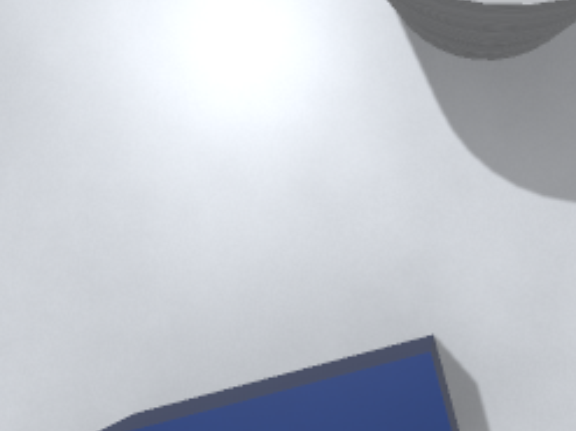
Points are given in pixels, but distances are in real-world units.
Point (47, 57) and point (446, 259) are 11.1 cm apart.
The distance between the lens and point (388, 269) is 27.6 cm.
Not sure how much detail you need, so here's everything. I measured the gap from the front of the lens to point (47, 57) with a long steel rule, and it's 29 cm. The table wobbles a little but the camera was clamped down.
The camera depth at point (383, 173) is 27.7 cm.
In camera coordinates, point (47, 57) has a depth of 29 cm.
